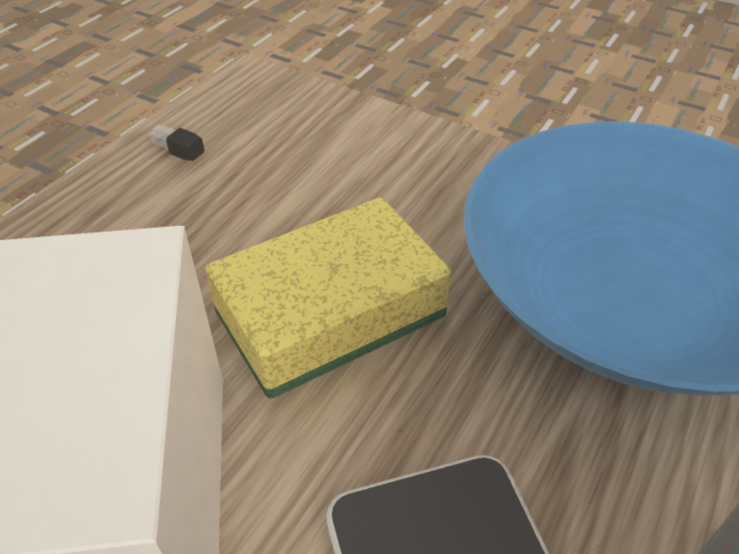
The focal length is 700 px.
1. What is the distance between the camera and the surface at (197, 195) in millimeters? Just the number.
412
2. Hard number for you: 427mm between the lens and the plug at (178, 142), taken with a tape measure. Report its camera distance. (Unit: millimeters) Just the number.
427
